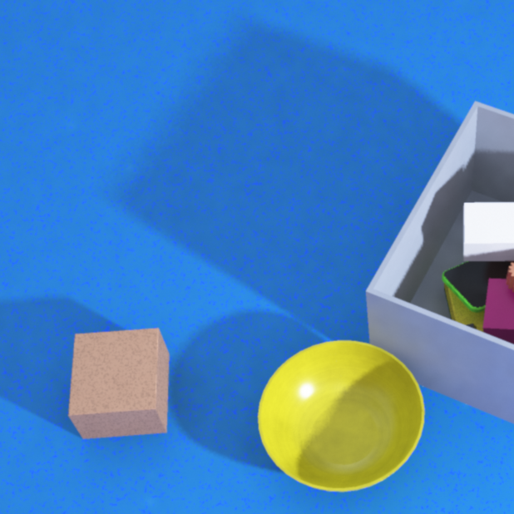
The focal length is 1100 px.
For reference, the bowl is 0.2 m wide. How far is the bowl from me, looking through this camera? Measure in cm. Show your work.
True size = 20.0 cm (given)
Edge pixels: (285, 471), (397, 359)
Size in pixels = √((397 - 285)² + (471 - 359)²) = 158 px
Distance = focal length × true size / size in pixels = 1100 × 20.0 / 158 = 139.2 cm
